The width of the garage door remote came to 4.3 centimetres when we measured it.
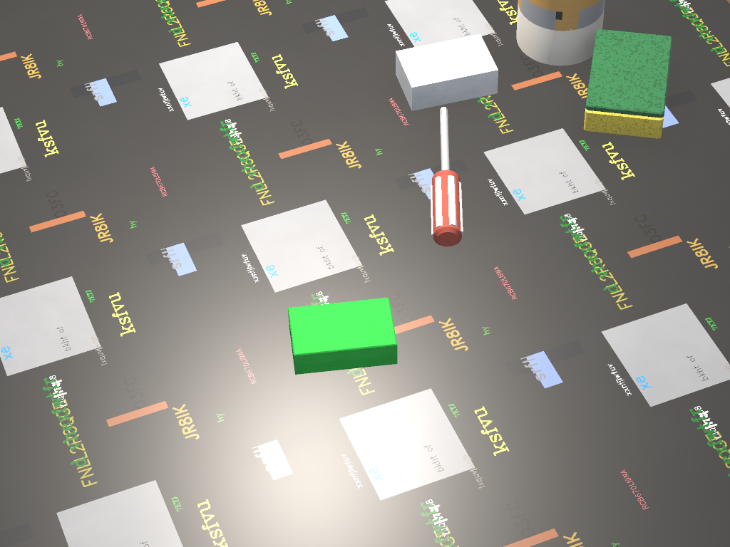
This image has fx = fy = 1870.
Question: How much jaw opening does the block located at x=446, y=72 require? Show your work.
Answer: Distance ≈ 162.2 cm
Opposite edges: (441, 42), (453, 102)
Size in pixels = sqrt((453 - 441)^2 + (102 - 42)^2) = 61 px
Real size = distance * size in pixels / focal length = 162.2 * 61 / 1870 = 5.3 cm
